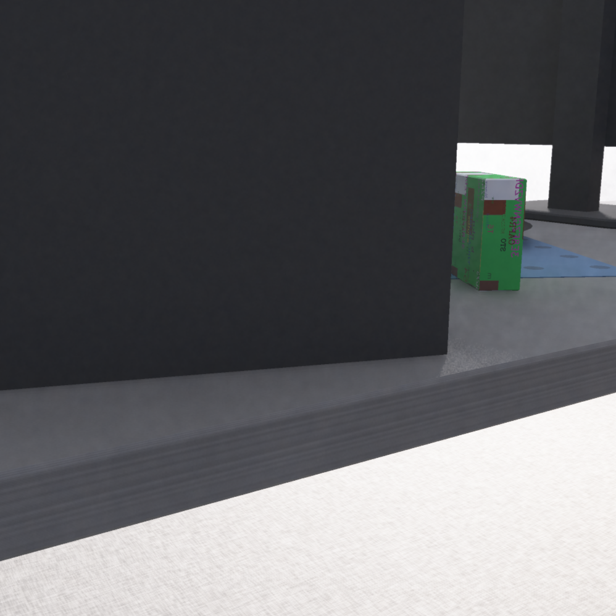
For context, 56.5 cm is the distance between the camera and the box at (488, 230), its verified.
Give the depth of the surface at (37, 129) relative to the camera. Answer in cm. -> The depth is 33.1 cm.
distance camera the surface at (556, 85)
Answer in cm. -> That's 109.7 cm.
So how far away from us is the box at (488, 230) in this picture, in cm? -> The stated value is 56.5 cm.
